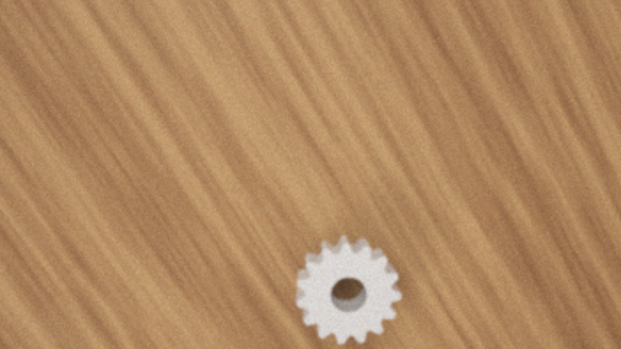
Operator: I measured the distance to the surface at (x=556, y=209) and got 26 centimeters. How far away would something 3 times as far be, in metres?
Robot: 0.78 m
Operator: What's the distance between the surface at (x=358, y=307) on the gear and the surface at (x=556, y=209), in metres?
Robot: 0.104 m
